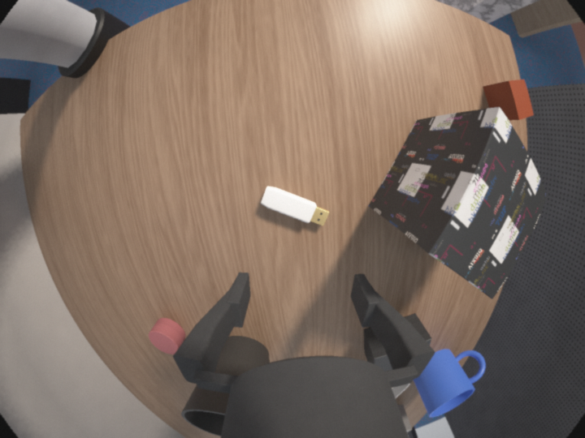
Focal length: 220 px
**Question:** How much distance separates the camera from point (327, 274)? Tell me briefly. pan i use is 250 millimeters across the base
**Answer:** Looks like 193 millimeters.

